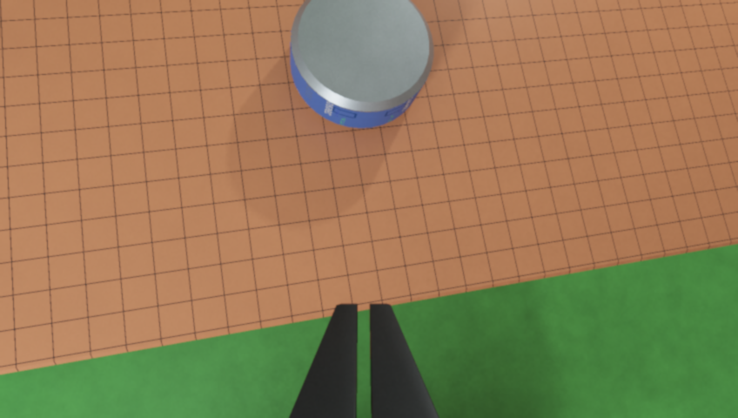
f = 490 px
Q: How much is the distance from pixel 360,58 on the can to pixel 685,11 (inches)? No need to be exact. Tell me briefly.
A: Estimated: 11 inches.
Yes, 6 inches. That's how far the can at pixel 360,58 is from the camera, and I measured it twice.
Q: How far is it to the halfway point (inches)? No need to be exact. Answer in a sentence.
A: That comes to 3 inches.
